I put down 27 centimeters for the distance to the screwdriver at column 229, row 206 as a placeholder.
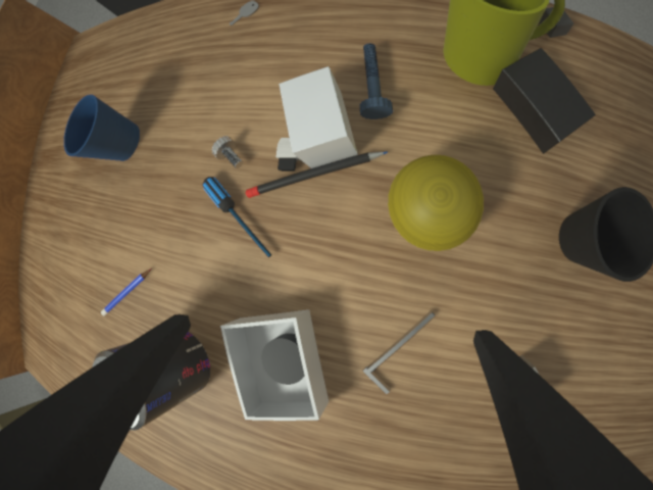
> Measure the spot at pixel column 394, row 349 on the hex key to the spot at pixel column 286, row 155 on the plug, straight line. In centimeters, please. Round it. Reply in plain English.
They're about 19 centimeters apart.
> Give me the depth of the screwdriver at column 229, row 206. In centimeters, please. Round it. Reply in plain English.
Its depth is about 29 centimeters.
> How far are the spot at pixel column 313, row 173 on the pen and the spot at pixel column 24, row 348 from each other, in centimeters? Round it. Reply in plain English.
I get 71 centimeters.
